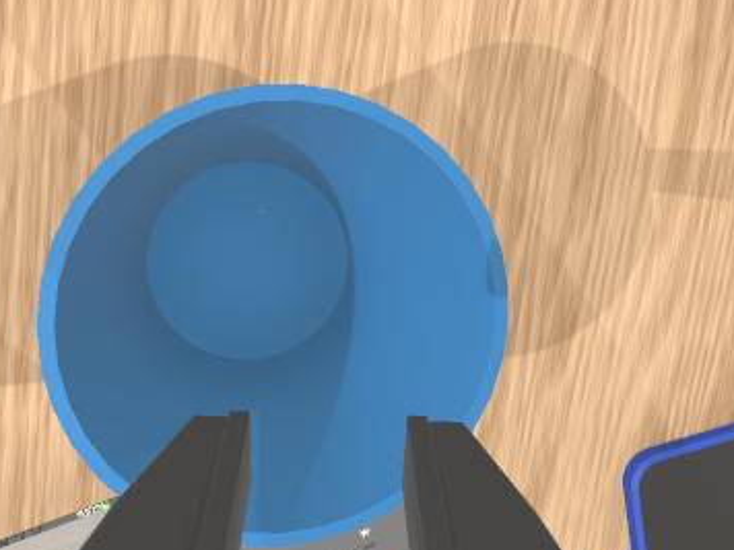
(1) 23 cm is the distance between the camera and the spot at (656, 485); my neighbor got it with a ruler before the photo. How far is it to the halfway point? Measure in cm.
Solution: 11.5cm
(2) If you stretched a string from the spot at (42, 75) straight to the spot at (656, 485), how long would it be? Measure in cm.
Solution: 20.2cm
